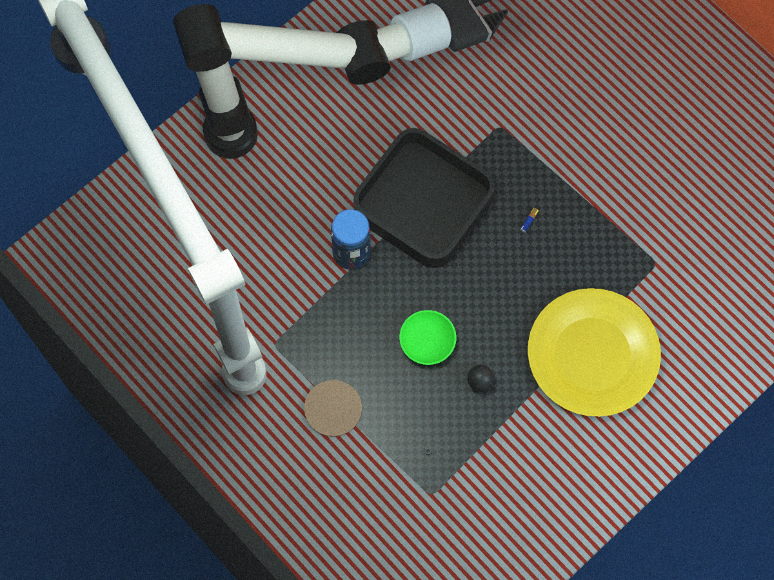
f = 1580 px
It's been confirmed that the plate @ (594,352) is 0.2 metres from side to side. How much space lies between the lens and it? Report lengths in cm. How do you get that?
Real size ≈ 20.0 cm (from the question)
Opposite edges: (527, 352), (660, 352)
Size in pixels = 660 − 527 = 133 px
Distance = focal length × real size ÷ size in pixels = 1580 × 20.0 ÷ 133 = 237.6 cm
